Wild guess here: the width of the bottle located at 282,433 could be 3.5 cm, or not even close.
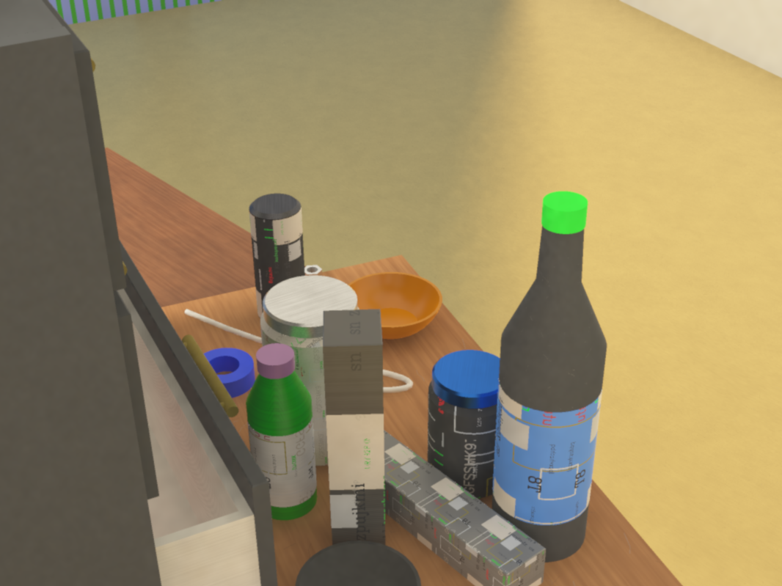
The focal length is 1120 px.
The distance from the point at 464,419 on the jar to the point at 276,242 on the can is 31.8 cm.
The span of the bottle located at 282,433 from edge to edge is 5.2 cm.
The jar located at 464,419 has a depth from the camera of 89.7 cm.
